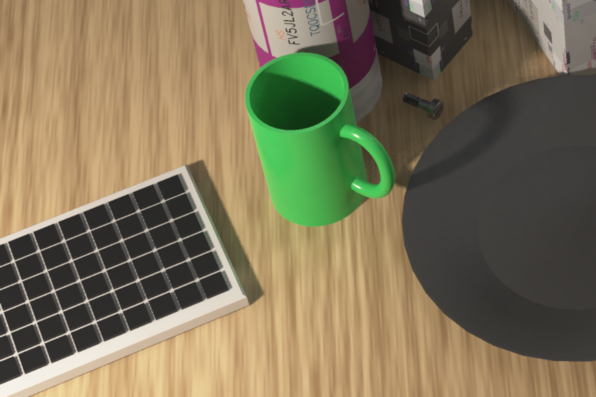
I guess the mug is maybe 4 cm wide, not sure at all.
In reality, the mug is 8 cm wide.
